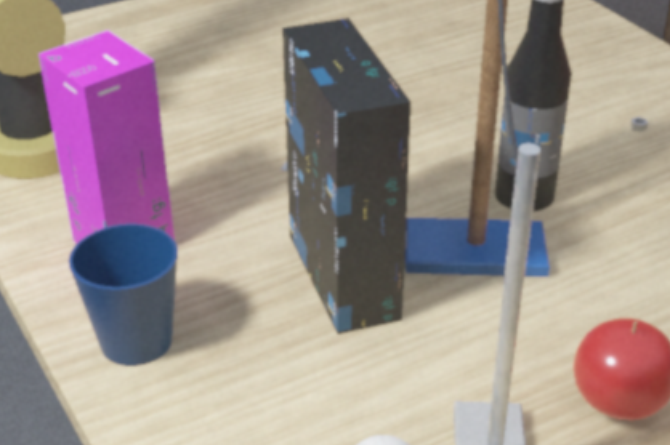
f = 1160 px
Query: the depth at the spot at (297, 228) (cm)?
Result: 106.2 centimetres
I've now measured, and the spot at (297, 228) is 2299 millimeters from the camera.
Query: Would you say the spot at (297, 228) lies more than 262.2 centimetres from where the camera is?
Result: no
